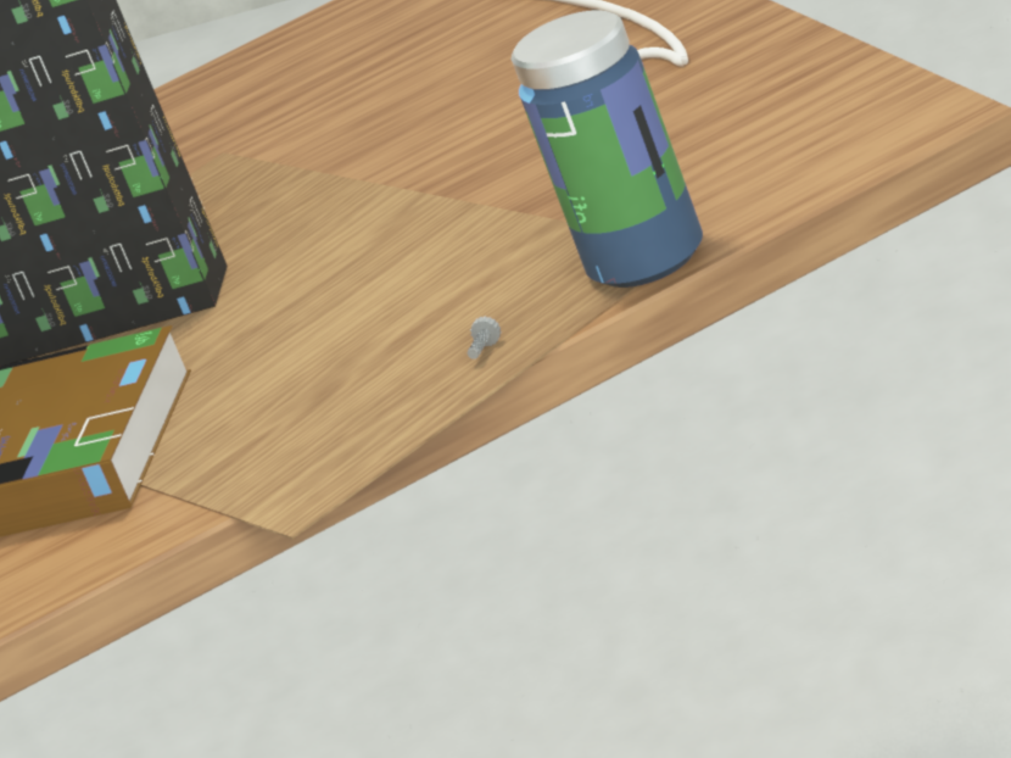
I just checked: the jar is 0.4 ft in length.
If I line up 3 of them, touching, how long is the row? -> 1.2 ft.
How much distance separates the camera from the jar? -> Approximately 5.1 ft.
